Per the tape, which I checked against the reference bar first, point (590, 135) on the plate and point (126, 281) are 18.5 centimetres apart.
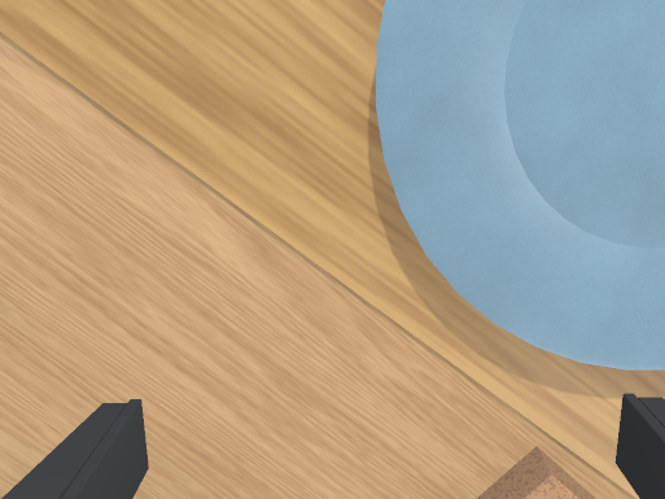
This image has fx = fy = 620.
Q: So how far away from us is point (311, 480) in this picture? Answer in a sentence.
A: The camera is separated from point (311, 480) by 26.9 centimetres.
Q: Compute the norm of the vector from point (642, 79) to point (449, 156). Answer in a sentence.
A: In the real scene, point (642, 79) and point (449, 156) are separated by 7.5 centimetres, point to point.
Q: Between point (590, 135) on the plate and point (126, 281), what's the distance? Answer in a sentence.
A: The 3D distance between point (590, 135) on the plate and point (126, 281) comes to 18.5 centimetres.
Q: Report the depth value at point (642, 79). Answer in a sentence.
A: The range from the camera to point (642, 79) is 21.5 centimetres.
